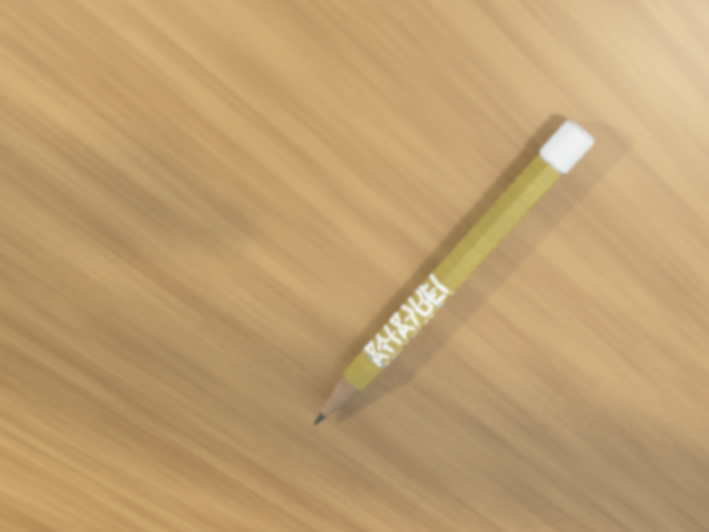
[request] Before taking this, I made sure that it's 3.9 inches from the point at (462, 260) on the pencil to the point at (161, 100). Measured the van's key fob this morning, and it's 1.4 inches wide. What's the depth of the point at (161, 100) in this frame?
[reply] 8.1 inches
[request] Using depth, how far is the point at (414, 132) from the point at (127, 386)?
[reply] 5.1 inches
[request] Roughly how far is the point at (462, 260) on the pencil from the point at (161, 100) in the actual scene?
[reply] 3.9 inches
